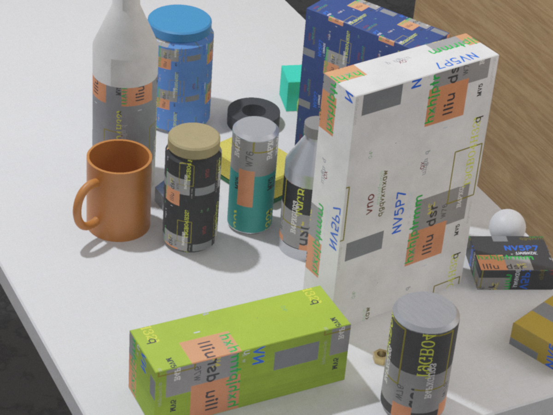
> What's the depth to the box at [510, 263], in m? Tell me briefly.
1.73 m or so.
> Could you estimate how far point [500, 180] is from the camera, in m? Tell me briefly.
2.48 m.
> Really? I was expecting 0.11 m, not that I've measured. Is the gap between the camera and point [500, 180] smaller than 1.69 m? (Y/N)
N
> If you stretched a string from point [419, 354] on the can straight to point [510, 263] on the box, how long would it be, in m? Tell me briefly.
About 0.29 m, straight-line.
